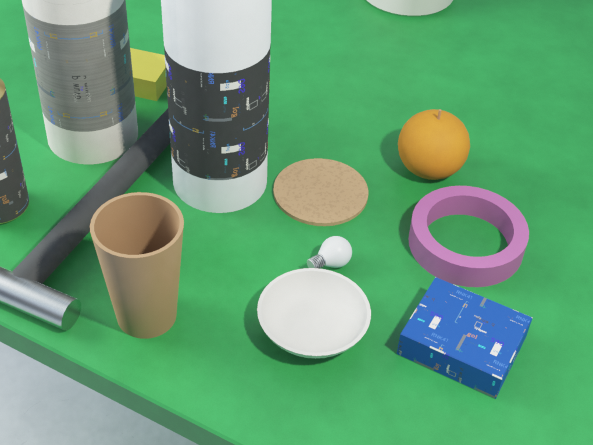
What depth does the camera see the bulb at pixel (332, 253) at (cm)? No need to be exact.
80
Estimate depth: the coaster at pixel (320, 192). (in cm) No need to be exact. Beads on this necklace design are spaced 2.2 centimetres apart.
88
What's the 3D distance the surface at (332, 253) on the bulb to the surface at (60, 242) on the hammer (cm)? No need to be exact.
23
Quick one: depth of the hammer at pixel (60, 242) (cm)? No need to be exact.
80
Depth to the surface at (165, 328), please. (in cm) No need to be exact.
76
